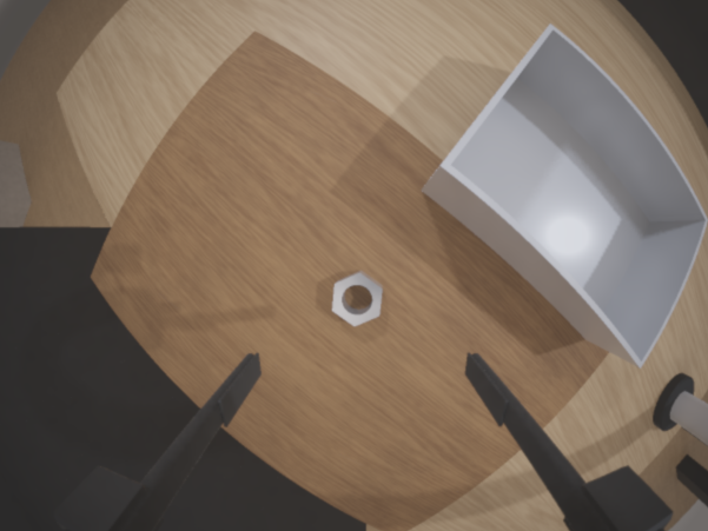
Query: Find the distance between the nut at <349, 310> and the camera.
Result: Around 25 centimeters
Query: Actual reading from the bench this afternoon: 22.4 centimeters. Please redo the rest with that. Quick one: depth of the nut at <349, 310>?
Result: 22.4 centimeters
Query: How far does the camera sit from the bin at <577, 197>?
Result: Around 20.8 centimeters
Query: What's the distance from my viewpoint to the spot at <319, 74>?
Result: Around 22.2 centimeters
